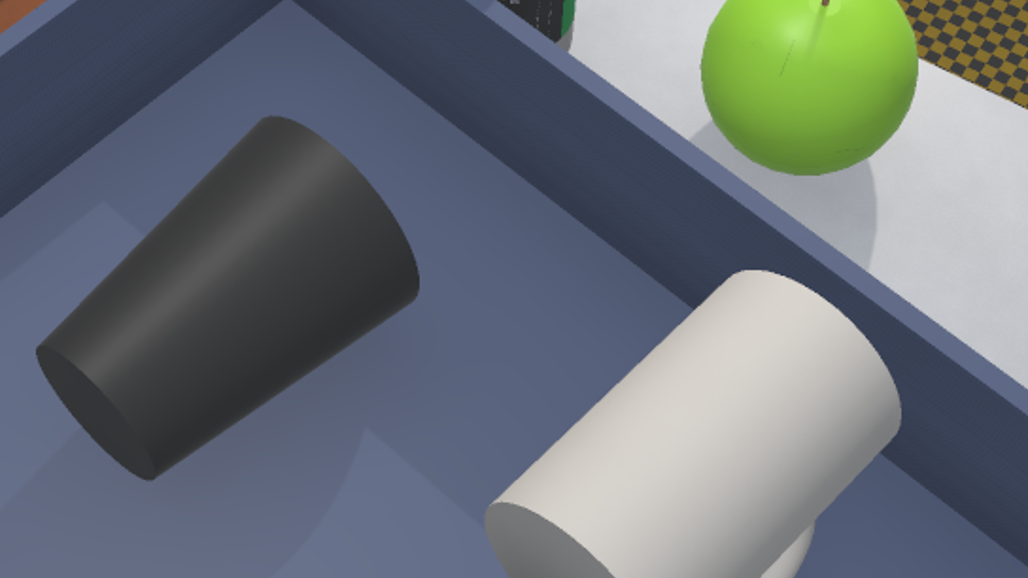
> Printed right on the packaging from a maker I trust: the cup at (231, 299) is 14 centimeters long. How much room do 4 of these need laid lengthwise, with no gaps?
56 centimeters
